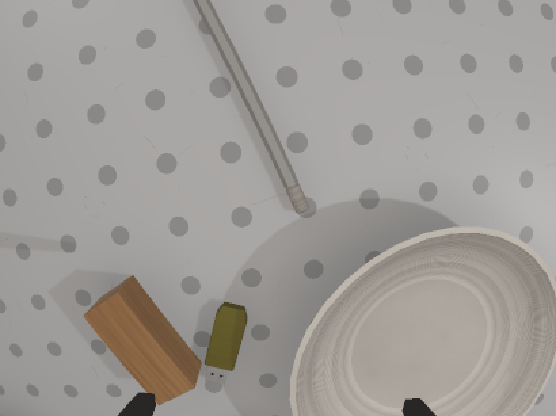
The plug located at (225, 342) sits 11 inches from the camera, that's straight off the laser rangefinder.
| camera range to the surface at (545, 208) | 11.1 inches |
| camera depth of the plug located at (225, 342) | 11 inches |
